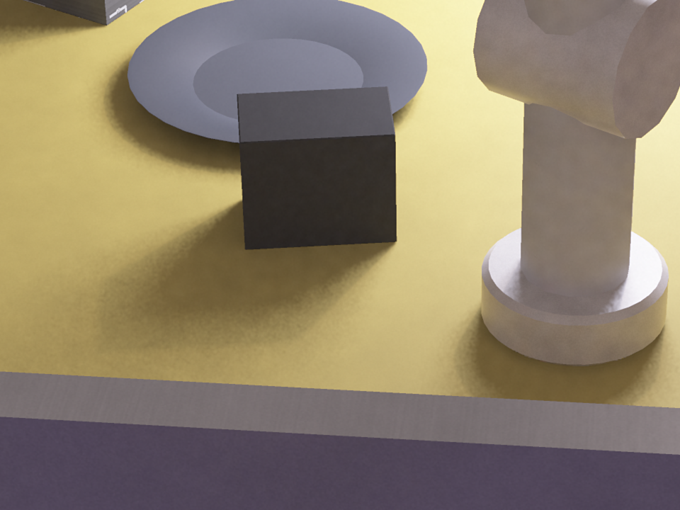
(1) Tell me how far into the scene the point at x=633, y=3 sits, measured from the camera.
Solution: 1.284 meters
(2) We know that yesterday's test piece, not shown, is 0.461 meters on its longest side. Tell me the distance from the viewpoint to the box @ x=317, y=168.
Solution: 1.466 meters
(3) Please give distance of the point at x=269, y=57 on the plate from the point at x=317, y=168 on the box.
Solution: 0.237 meters
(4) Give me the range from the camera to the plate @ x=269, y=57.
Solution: 1.685 meters
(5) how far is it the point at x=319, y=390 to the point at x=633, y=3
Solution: 0.658 meters
